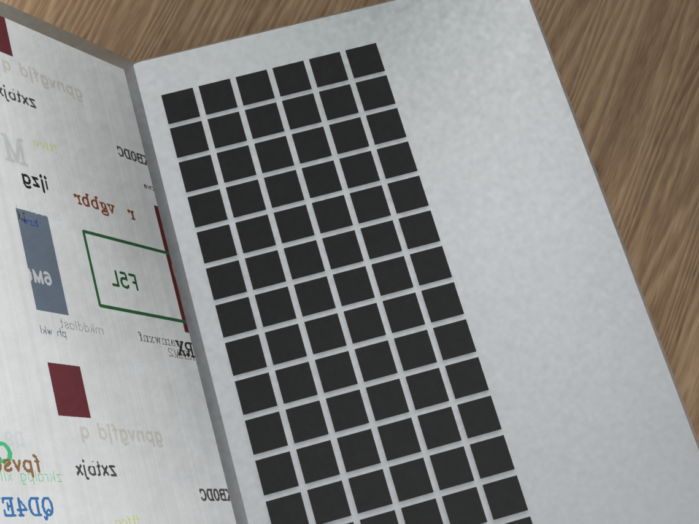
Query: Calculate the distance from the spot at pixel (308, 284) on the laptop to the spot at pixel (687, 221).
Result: Approx. 19 cm.
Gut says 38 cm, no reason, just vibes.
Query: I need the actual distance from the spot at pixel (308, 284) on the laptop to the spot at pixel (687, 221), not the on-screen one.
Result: Approx. 19 cm.
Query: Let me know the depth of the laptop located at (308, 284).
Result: Approx. 60.4 cm.
